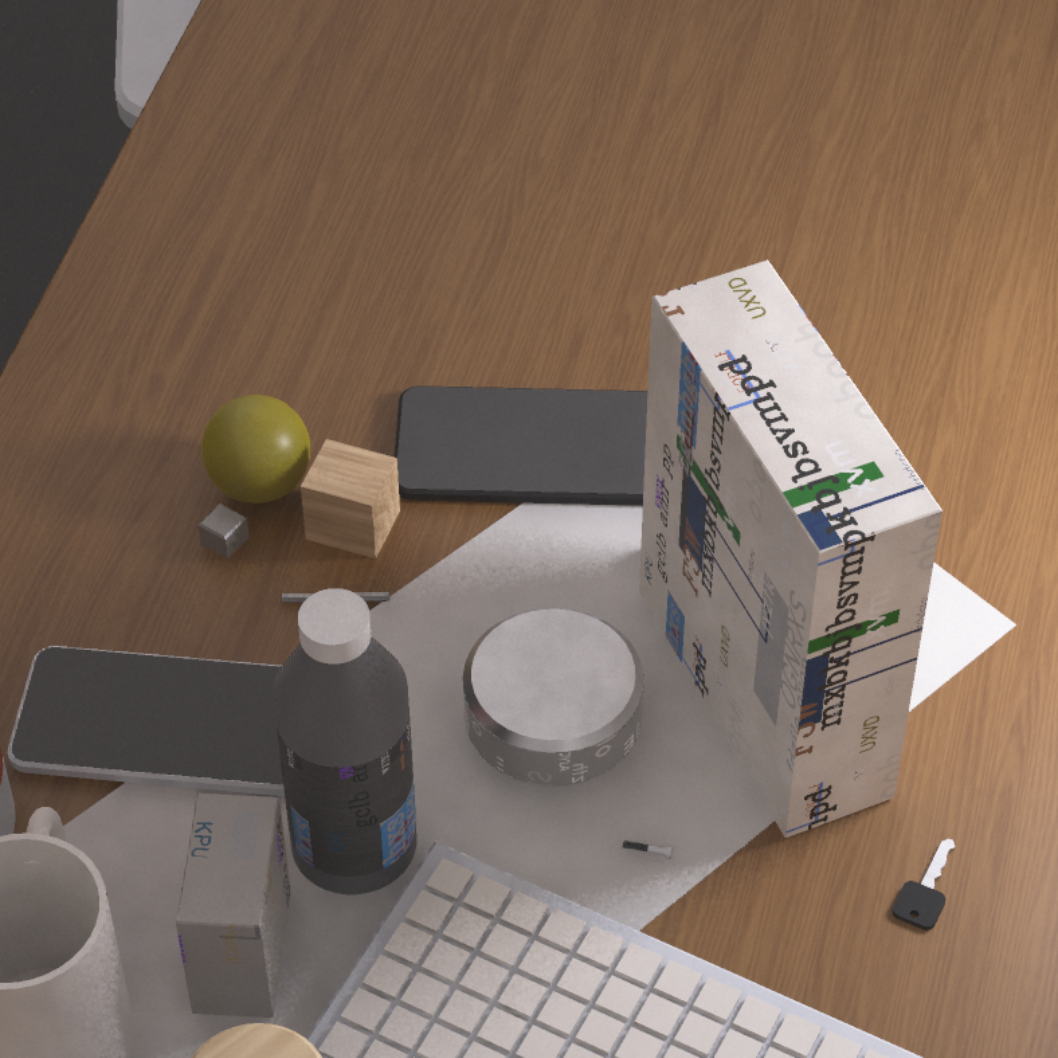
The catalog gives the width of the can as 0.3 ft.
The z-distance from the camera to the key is 4.6 ft.
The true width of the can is 0.3 ft.
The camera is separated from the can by 4.8 ft.
